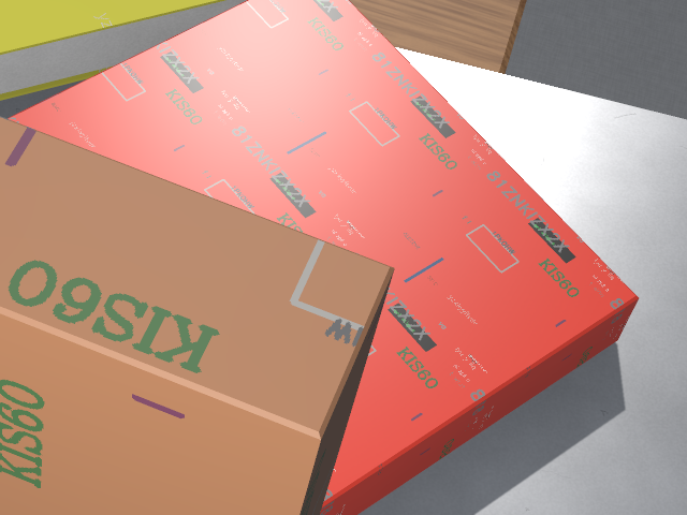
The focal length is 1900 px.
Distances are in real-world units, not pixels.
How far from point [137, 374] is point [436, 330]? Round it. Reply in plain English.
Estimated: 8 in.
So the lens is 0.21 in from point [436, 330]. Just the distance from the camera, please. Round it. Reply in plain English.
Roughly 19 in. The 0.21 in figure must have the wrong number or unit.
